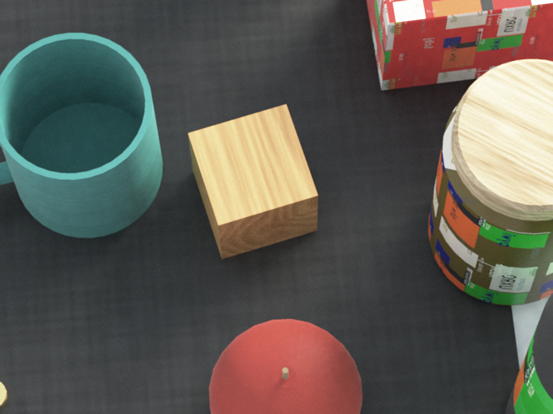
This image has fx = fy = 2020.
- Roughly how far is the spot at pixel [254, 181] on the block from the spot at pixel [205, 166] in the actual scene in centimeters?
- 2.3 centimetres
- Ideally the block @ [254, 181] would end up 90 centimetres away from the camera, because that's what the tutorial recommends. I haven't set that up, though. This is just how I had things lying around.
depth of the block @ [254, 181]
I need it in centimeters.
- 90.5 centimetres
